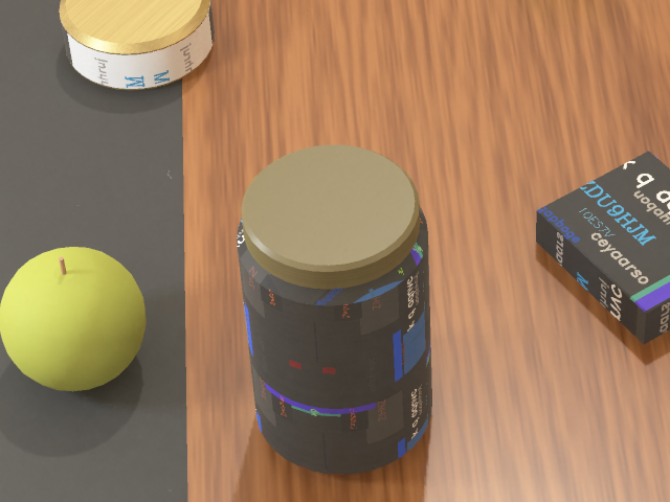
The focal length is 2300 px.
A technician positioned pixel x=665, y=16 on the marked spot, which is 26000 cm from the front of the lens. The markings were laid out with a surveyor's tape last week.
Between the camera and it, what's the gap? Roughly 130.8 cm. The 26000 cm figure must have the wrong number or unit.
